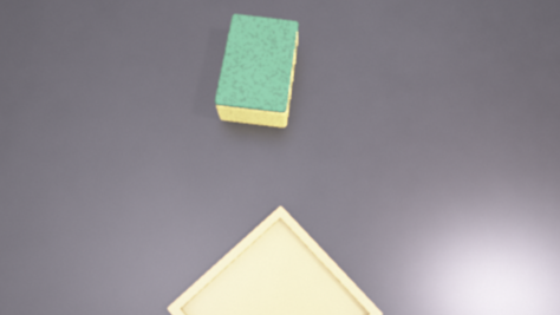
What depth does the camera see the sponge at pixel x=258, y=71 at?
approximately 0.41 m
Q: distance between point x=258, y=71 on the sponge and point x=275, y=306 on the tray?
approximately 0.24 m
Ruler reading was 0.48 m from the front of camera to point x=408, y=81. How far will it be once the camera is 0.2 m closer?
0.28 m
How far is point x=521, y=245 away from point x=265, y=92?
approximately 0.33 m
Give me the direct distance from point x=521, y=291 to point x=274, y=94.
approximately 0.33 m
